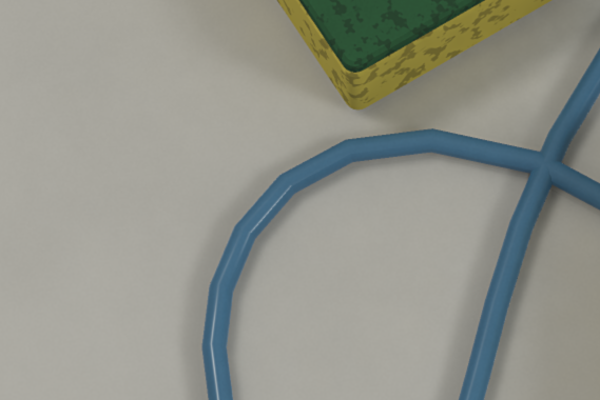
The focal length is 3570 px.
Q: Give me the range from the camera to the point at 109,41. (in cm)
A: Estimated at 93.3cm.
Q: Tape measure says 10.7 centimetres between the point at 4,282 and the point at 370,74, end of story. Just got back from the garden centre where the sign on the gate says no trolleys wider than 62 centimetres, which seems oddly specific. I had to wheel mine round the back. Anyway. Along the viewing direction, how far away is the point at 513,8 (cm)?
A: The camera is 91.8cm from the point at 513,8.
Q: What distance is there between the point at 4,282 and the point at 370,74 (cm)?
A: It comes to 10.7cm.
